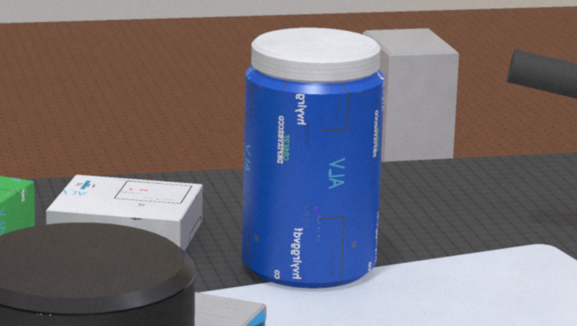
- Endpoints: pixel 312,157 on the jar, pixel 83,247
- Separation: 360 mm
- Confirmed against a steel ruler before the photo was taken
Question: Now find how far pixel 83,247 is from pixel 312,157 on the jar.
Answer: 360 mm

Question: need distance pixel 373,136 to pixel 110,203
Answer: 158 mm

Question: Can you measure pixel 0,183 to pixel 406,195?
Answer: 279 mm

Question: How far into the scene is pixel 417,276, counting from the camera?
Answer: 997 mm

